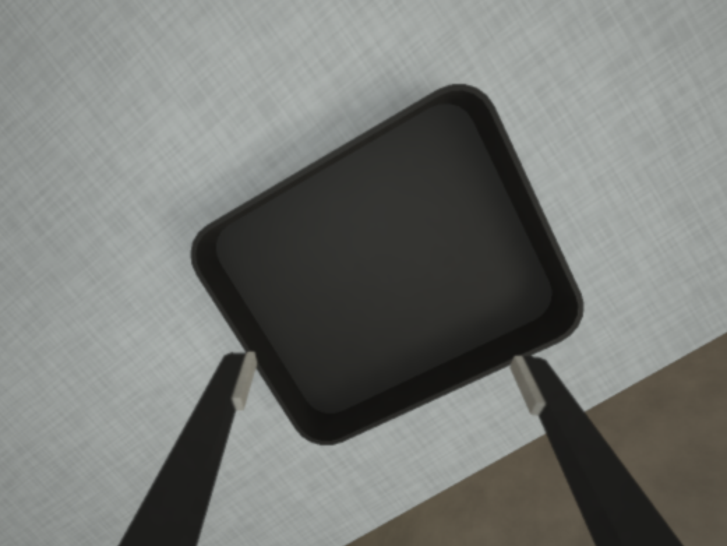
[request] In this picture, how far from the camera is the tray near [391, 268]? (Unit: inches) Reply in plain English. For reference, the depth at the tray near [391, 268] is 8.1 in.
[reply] I'll go with the given 8.1 in.
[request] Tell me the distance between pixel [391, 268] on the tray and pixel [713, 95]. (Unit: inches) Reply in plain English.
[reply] It comes to 7.8 in.
